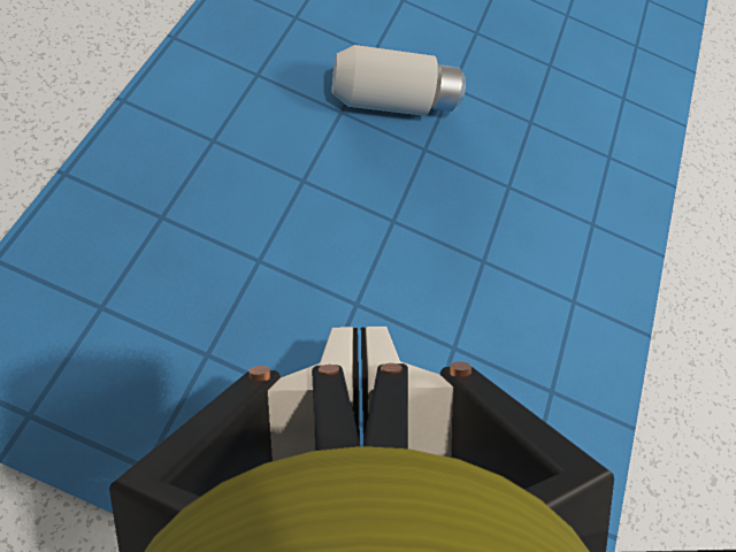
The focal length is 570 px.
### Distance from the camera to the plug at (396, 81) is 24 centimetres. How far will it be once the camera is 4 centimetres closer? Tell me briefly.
It works out to 20 centimetres.

